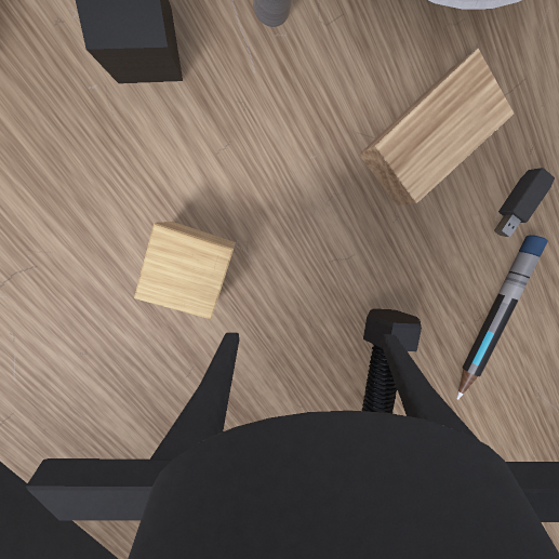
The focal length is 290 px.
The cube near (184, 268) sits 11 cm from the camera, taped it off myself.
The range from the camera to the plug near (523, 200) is 14.1 cm.
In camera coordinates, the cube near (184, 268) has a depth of 11 cm.
